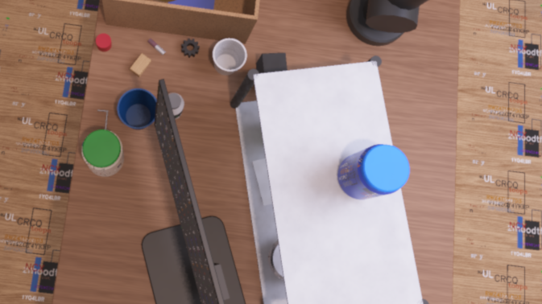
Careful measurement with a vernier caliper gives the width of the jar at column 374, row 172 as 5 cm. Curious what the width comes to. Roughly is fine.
5 cm
